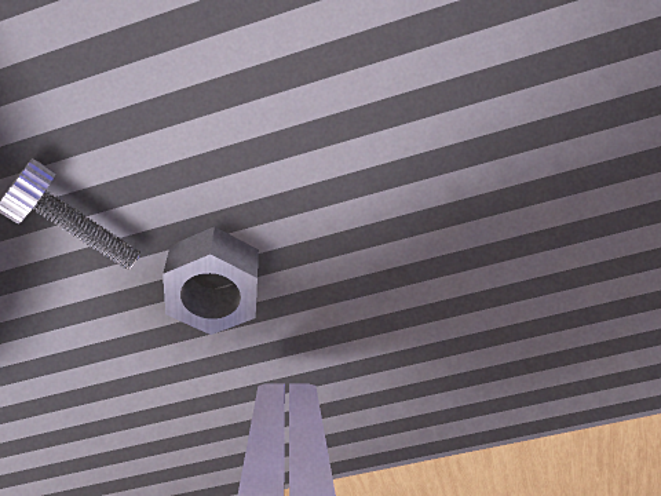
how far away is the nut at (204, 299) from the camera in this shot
134 millimeters
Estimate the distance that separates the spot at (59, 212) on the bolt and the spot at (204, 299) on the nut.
36 millimeters
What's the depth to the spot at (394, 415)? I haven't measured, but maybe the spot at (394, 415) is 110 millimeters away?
169 millimeters
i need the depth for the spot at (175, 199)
123 millimeters
